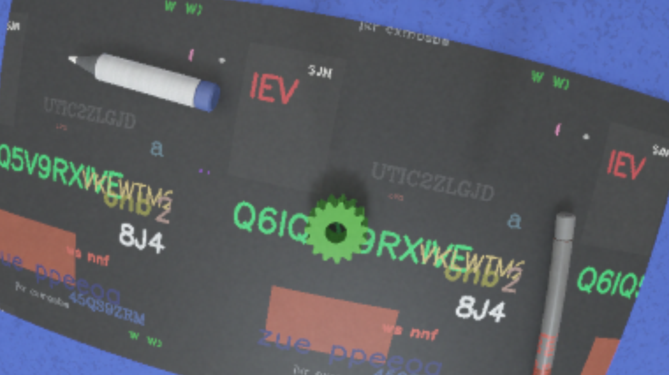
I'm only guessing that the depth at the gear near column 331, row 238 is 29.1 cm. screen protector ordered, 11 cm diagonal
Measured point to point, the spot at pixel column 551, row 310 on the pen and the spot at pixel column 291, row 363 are 15 cm apart.
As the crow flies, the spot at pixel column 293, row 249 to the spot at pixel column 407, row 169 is 7.3 cm.
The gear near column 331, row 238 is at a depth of 24.1 cm.
